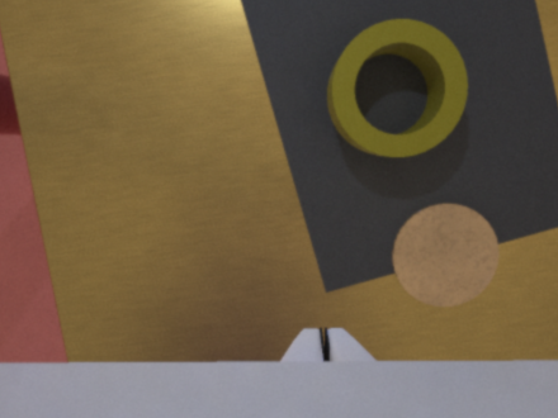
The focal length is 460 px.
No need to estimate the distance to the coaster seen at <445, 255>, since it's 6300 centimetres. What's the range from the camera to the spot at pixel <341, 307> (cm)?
Somewhere near 46 centimetres.

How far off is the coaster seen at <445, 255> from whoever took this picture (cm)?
I think there's been a mix-up: it looks like 44.6 centimetres, not 6300 centimetres.

